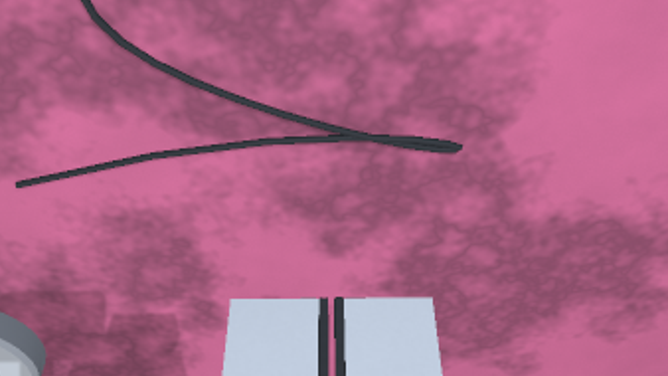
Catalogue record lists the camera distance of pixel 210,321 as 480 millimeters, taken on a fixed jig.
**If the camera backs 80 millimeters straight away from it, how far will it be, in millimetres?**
560 millimeters.

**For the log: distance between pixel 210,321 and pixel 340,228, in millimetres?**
112 millimeters.

